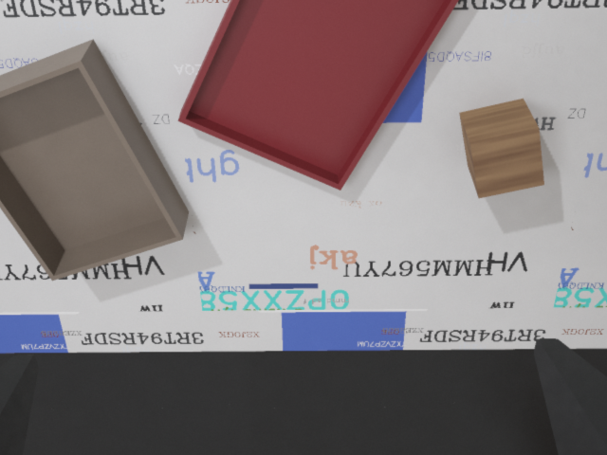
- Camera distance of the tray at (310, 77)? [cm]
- 43.1 centimetres
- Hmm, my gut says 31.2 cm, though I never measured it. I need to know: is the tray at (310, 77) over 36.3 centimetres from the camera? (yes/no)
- Yes
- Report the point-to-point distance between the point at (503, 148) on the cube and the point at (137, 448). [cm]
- 143.9 centimetres
